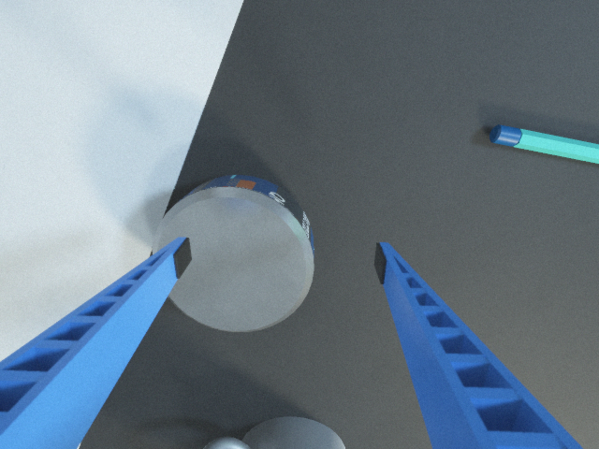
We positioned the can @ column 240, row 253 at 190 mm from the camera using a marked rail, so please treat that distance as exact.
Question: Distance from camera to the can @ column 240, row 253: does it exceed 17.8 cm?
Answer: yes

